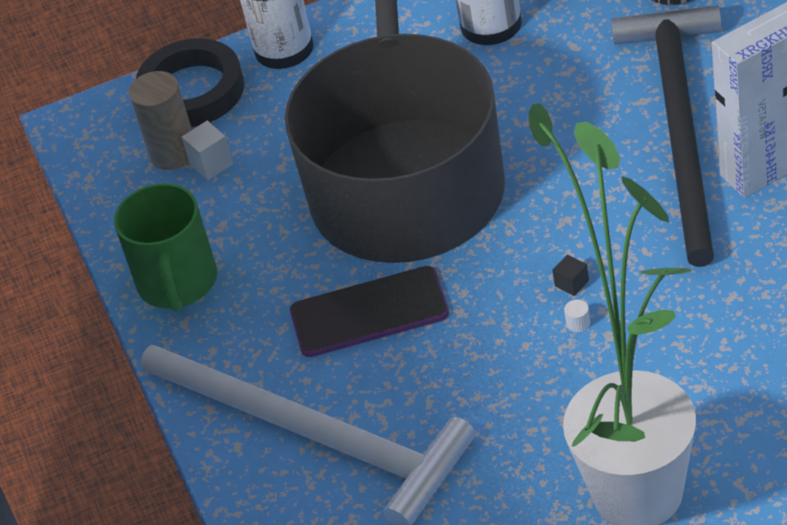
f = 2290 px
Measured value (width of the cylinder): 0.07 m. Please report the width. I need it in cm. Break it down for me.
Actual span: about 7.0 cm (from the question)
Answer: 7.0 cm
